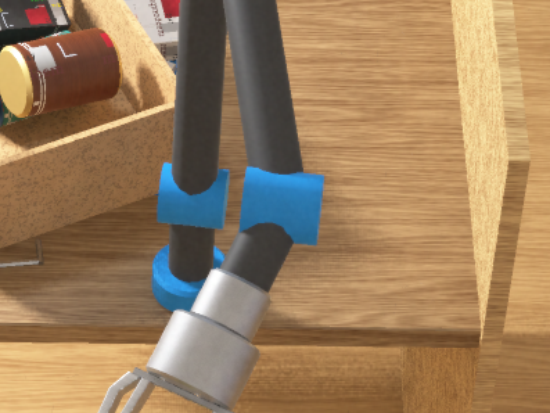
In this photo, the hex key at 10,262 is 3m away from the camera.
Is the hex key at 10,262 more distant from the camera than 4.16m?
No.
